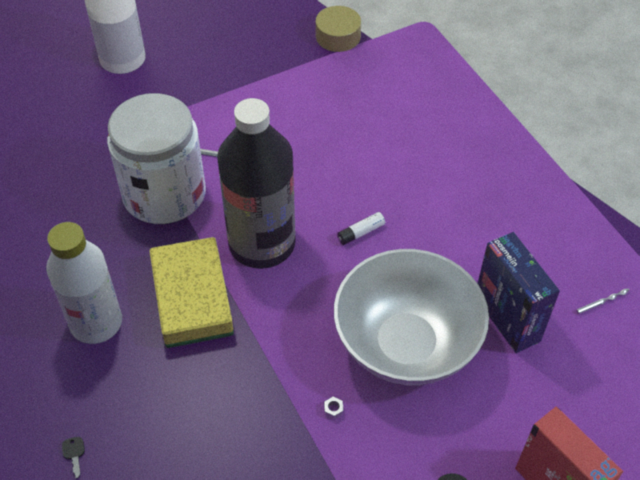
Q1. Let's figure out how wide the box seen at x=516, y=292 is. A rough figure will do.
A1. 0.1 meters

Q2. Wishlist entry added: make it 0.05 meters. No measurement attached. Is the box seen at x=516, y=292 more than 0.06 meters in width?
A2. Yep

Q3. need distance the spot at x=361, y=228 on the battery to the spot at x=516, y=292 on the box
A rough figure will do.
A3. 0.19 meters

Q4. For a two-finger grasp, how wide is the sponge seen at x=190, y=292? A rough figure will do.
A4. 0.06 meters

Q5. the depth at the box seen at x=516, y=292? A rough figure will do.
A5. 0.85 meters

